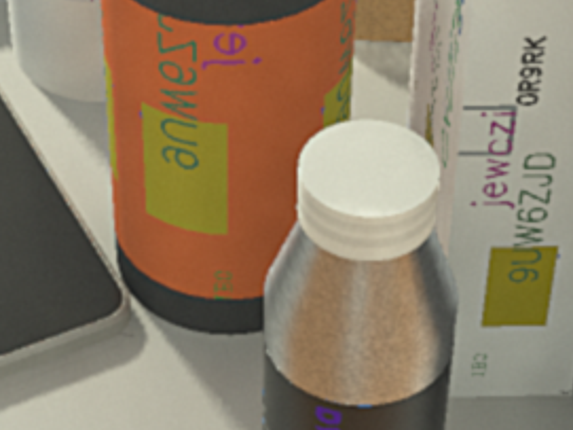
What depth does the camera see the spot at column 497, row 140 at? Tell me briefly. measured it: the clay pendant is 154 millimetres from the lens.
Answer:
It's 480 millimetres away.
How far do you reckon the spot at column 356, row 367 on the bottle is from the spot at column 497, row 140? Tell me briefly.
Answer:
Somewhere around 75 millimetres.
